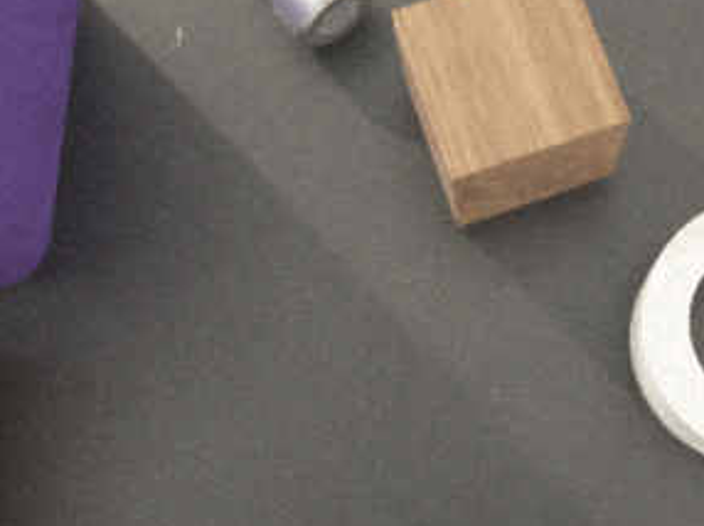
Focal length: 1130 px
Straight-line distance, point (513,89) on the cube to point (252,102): 6.3 cm.
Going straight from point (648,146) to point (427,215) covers 4.7 cm.
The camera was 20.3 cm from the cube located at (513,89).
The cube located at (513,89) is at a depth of 20.3 cm.
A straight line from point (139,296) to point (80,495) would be 4.1 cm long.
